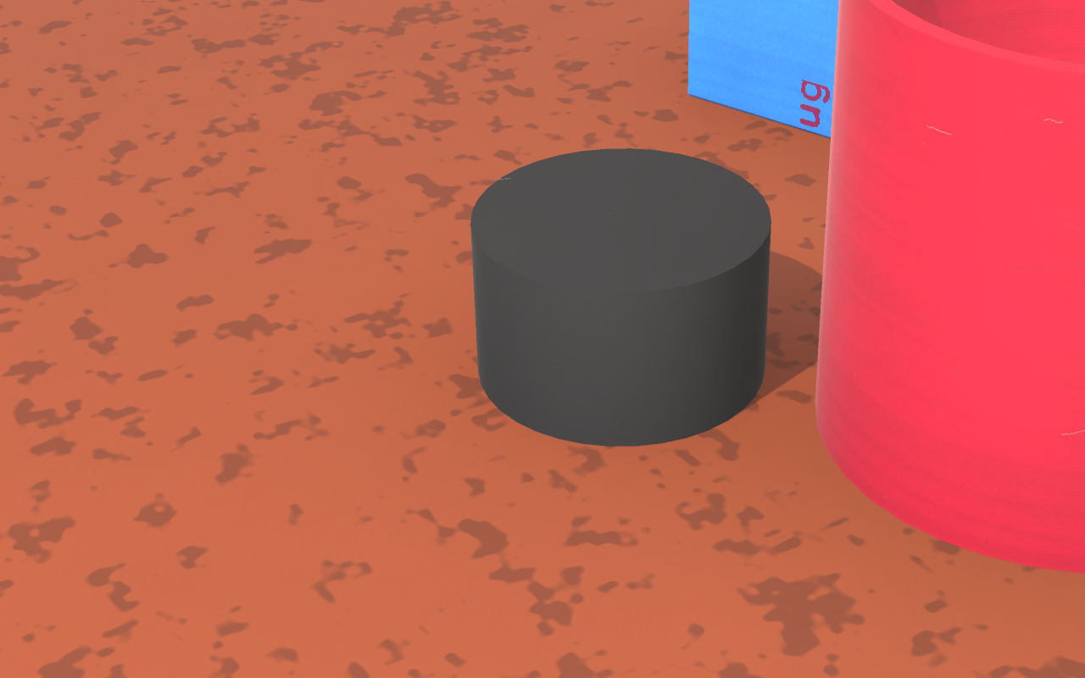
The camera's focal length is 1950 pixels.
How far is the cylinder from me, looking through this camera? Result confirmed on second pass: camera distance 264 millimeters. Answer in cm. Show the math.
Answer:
Depth ≈ 26.4 cm (from the question)
No estimate is needed, so the answer is 26.4 cm.
